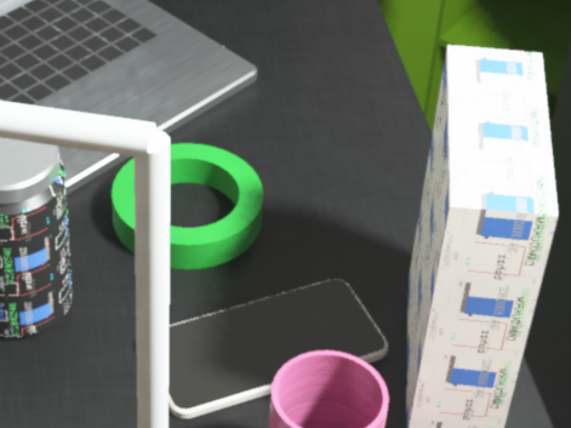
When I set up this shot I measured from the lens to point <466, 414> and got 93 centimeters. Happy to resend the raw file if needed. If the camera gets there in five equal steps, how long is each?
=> 18.6 centimeters.
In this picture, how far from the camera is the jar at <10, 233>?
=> Approximately 92.7 centimeters.
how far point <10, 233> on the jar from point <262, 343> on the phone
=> Approximately 19.5 centimeters.
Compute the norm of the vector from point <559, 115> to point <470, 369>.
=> Approximately 85.9 centimeters.
